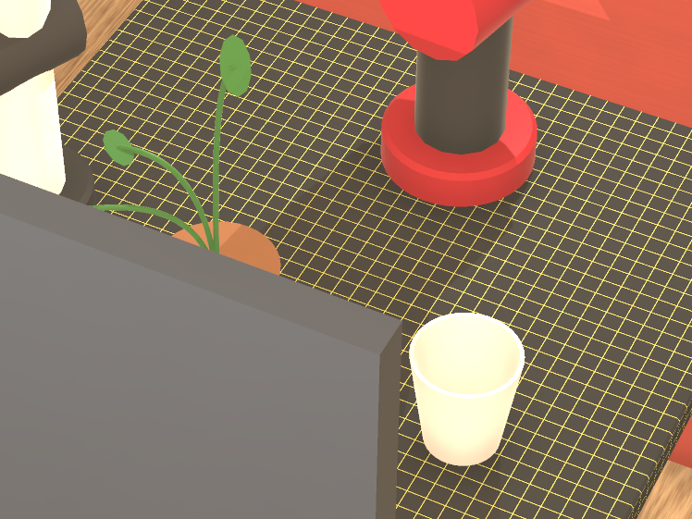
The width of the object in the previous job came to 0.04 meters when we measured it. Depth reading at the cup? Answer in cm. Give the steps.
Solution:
Actual size ~ 7.0 cm
Edge pixels: (412, 372), (511, 403)
Size in pixels = sqrt((511 - 412)**2 + (403 - 372)**2) = 104 px
Focal length ~ 2360 px
Depth = focal length * actual size / size in pixels = 2360 * 7.0 / 104 = 158.8 cm
